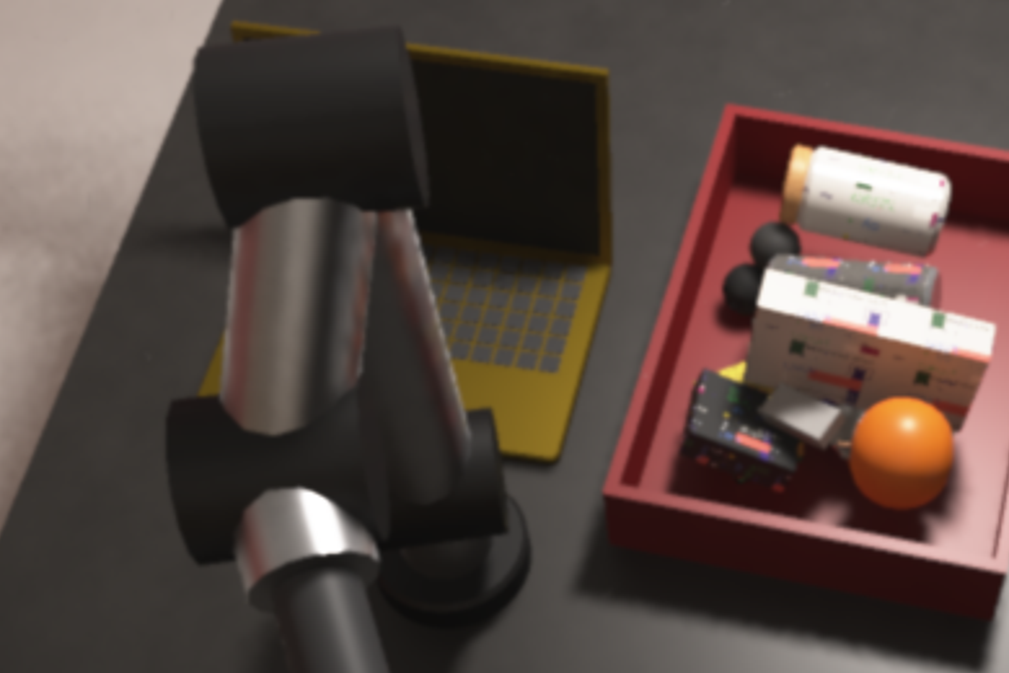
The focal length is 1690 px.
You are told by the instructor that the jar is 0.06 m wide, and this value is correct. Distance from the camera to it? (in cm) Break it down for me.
True span = 6.0 cm, as given
Opposite edges: (855, 242), (873, 162)
Apparent span = √((873 − 855)² + (242 − 162)²) = 82 px
Depth = focal length × true span / apparent span = 1690 × 6.0 / 82 = 123.7 cm
